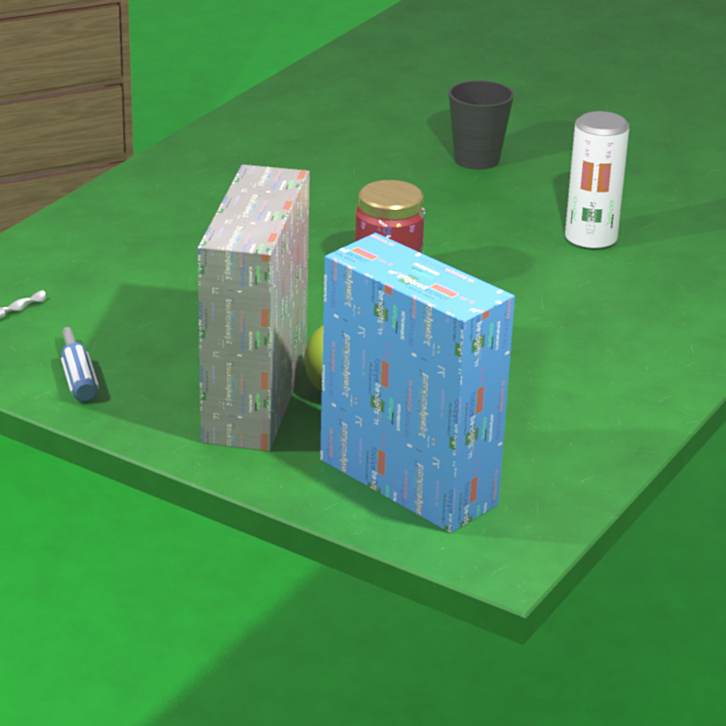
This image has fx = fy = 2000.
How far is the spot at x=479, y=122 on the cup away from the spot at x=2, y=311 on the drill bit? Roughly 59cm.
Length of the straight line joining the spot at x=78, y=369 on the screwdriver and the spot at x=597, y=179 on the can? My estimate is 58cm.
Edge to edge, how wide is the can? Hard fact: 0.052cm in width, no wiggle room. It looks closer to 5cm, so I'd double-check that 0.052cm.
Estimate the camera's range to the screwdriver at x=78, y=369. Estimated at 182cm.
